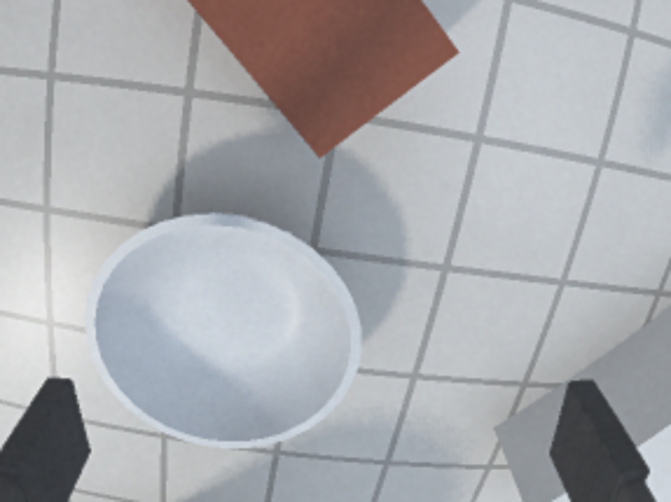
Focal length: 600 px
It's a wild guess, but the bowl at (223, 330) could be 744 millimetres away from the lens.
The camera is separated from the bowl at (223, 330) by 186 millimetres.
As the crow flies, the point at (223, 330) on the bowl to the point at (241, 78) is 78 millimetres.
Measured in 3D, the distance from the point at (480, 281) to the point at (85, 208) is 126 millimetres.
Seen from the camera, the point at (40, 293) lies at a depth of 182 millimetres.
